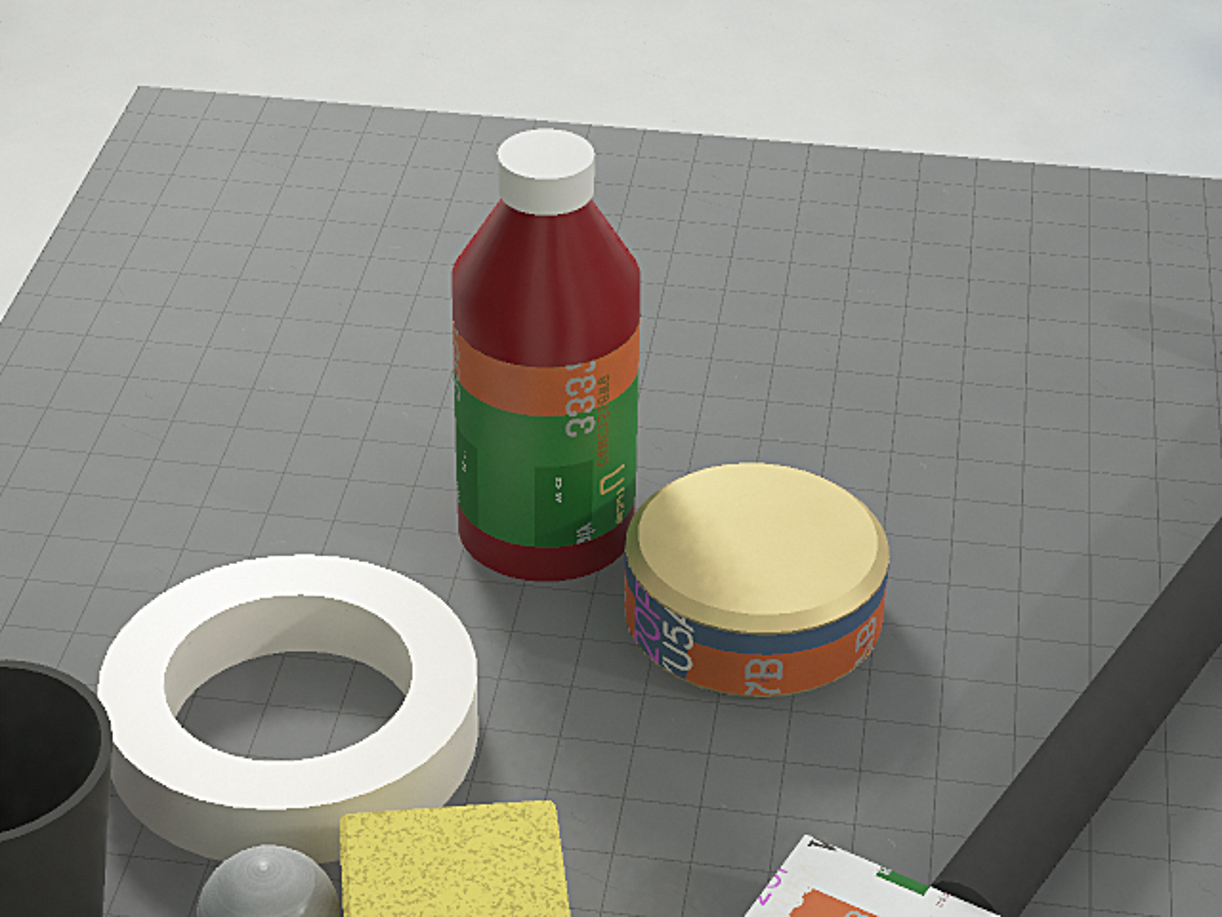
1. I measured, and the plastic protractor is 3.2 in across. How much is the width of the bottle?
About 2.3 in across.
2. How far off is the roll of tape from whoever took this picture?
It's about 33 in away.
